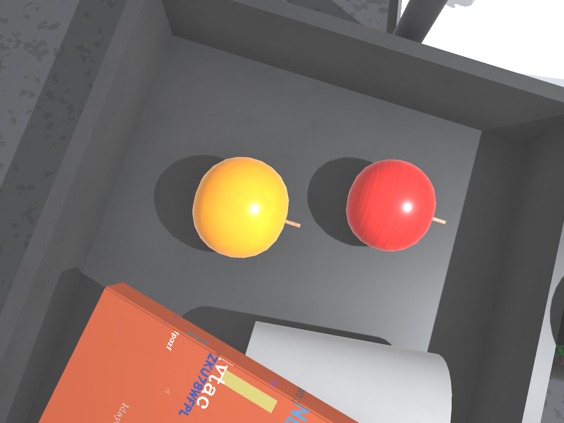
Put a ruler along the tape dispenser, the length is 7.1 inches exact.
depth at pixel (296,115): 15.5 inches.
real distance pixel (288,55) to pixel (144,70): 4 inches.
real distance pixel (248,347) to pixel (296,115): 7.1 inches.
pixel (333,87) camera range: 15.7 inches.
